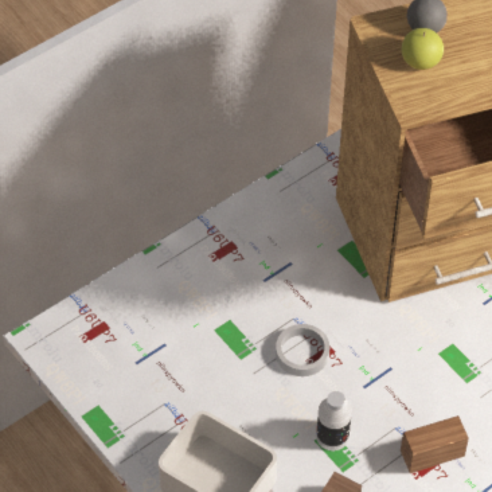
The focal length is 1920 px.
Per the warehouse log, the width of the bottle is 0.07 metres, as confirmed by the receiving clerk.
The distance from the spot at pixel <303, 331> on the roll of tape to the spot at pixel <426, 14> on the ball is 0.83 metres.
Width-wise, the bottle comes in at 0.07 metres.
